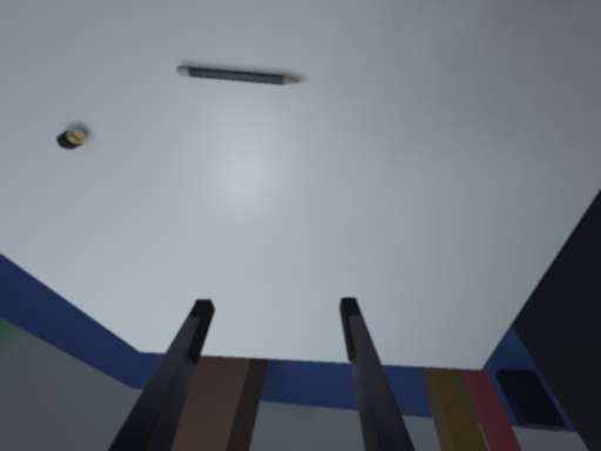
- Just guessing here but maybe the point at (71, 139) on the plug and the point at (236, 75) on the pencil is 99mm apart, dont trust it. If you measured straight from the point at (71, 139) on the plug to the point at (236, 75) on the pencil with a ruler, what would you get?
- They're about 239mm apart.
